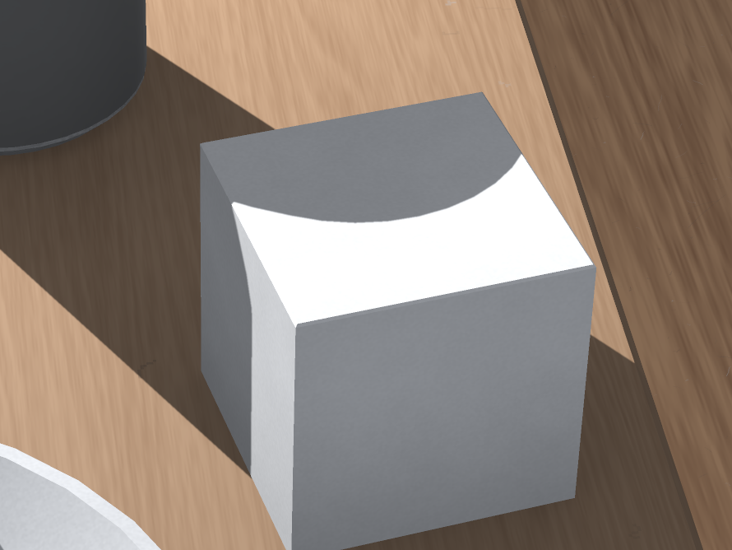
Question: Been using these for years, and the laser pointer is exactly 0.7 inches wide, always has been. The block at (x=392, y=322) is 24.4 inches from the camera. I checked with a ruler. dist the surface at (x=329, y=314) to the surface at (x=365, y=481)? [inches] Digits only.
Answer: 1.8

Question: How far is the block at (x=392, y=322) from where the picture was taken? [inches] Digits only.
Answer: 24.4

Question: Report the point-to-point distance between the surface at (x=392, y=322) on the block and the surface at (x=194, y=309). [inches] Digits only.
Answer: 4.1

